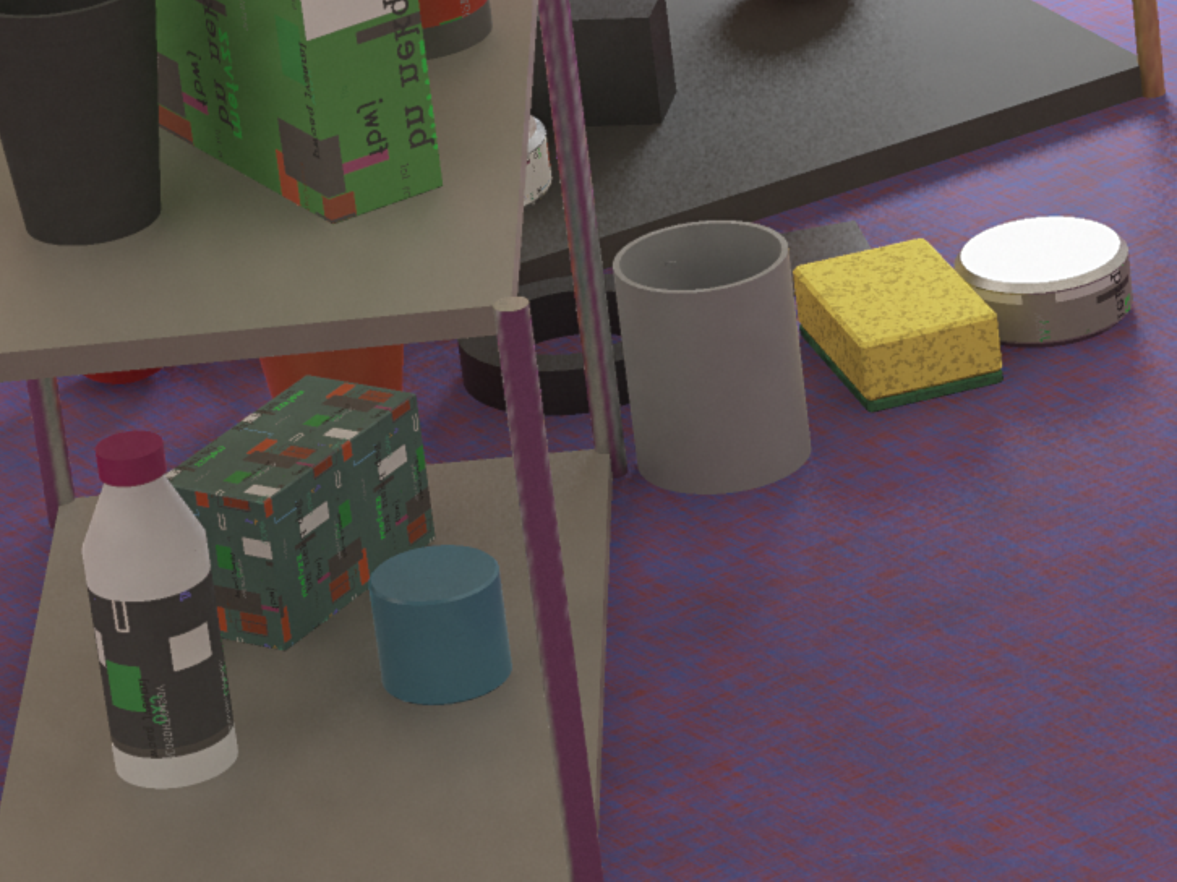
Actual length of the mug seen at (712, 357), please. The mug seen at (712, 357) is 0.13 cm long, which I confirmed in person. Roughly 0.13 meters. The 0.13 cm figure must have the wrong number or unit.
